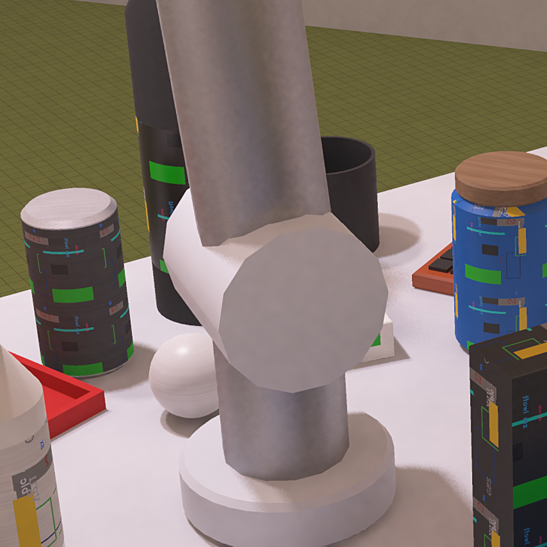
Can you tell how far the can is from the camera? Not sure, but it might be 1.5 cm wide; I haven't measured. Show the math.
Physical size ≈ 6.5 cm
Edge pixels: (31, 289), (125, 277)
Apparent size = sqrt((125 - 31)^2 + (289 - 277)^2) = 95 px
Focal length ≈ 1750 px
Depth = focal length * physical size / apparent size = 1750 * 6.5 / 95 = 119.7 cm
